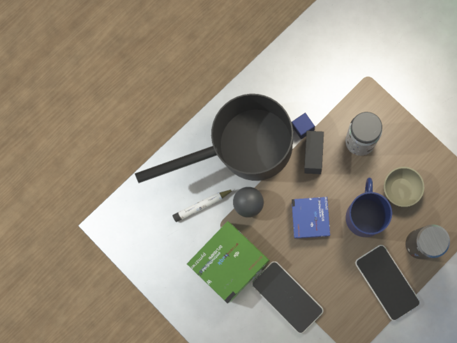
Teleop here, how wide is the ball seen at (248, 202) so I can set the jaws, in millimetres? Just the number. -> 63
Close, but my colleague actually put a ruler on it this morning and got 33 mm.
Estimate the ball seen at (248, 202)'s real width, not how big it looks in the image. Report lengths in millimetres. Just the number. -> 33
